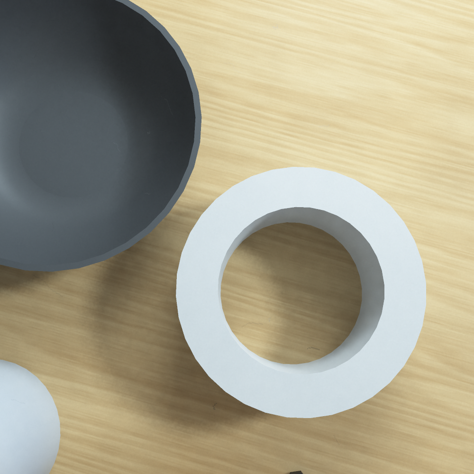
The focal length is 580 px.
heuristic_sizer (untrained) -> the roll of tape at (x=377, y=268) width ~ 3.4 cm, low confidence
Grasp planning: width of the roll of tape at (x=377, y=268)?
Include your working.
Depth ≈ 26.6 cm
Endpoints: (176, 292), (425, 292)
Span in the image = 425 - 176 = 249 px
Actual span = depth * span in the image / focal length = 26.6 * 249 / 580 = 11.4 cm
